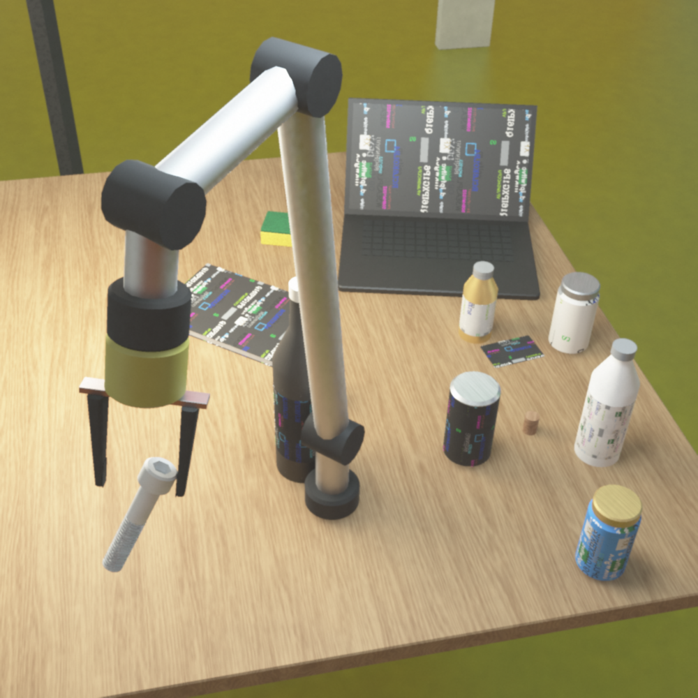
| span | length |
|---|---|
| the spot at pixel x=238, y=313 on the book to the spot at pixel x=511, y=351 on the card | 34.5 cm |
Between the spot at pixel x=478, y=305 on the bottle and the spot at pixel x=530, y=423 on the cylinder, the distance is 17 cm.
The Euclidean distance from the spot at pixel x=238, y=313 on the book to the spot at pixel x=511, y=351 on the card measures 34.5 cm.
